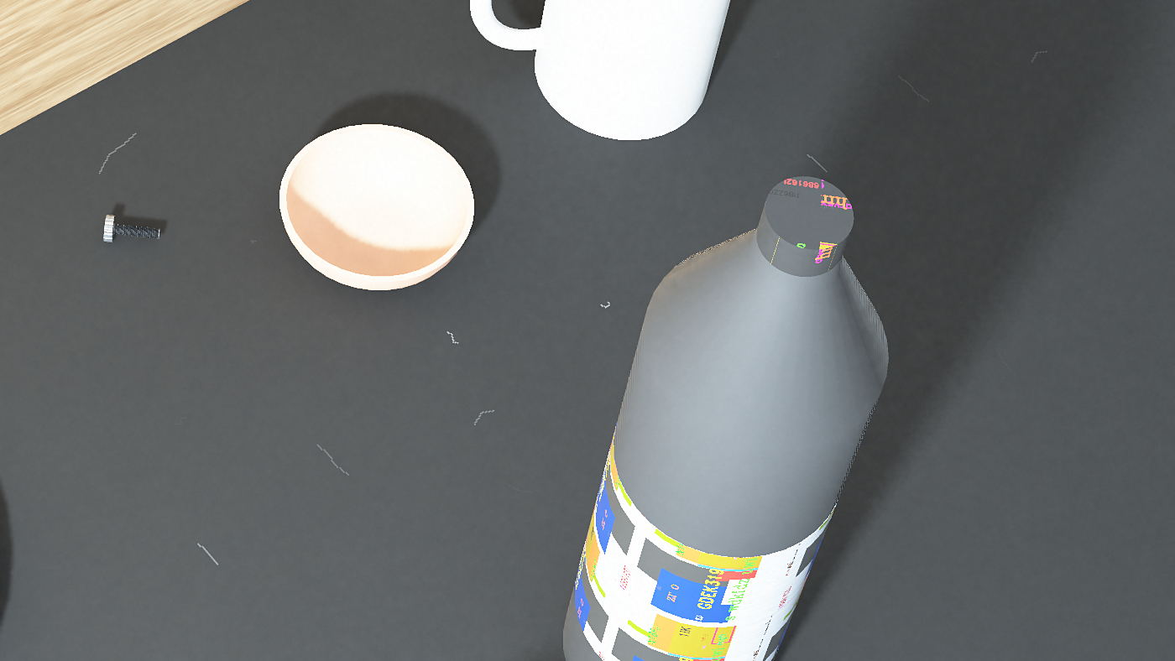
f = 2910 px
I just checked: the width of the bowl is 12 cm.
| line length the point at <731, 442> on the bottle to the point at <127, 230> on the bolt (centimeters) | 54.7 |
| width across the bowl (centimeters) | 12 |
